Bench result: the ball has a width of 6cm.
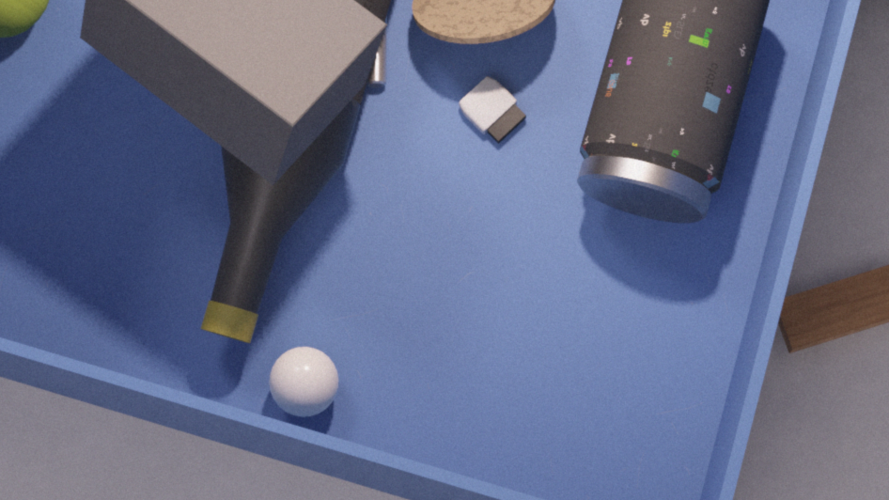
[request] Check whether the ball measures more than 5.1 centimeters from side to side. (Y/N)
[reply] Y.
